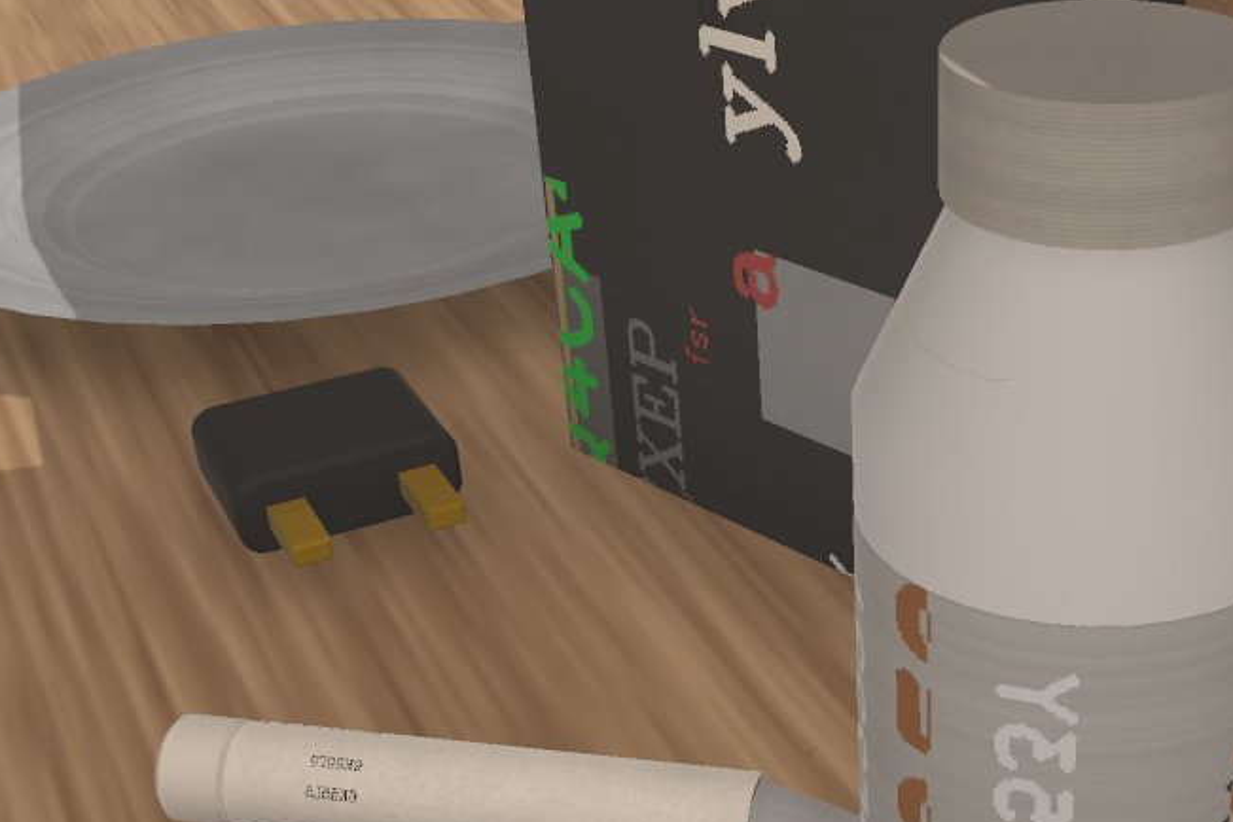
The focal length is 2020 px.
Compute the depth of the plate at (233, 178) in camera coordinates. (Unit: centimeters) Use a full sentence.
The camera is separated from the plate at (233, 178) by 46.4 cm.
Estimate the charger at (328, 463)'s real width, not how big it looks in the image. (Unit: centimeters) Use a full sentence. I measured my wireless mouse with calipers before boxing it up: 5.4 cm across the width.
The true width of the charger at (328, 463) is 3.9 cm.
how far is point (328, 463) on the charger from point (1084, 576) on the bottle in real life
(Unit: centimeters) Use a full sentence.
Measured point to point, point (1084, 576) on the bottle and point (328, 463) on the charger are 18.2 cm apart.
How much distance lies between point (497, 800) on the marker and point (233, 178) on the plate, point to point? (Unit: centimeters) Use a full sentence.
The distance from point (497, 800) on the marker to point (233, 178) on the plate is 26 cm.
